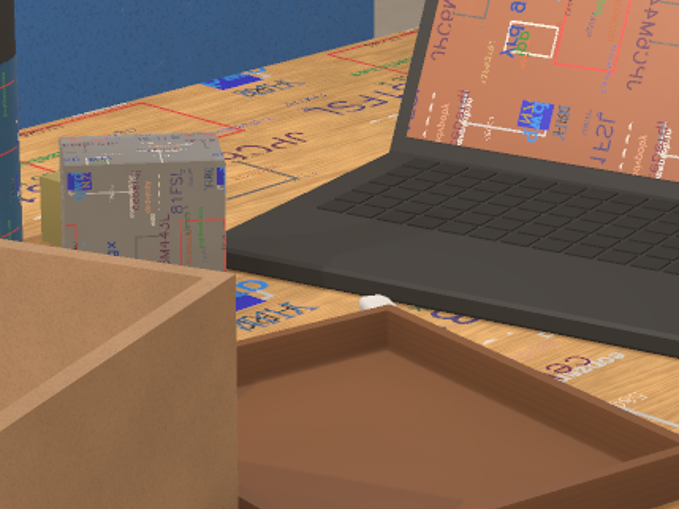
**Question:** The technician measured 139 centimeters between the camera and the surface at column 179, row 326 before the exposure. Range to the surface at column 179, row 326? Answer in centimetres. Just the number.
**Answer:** 139

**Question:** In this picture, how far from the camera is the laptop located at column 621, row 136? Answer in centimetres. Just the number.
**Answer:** 206.6

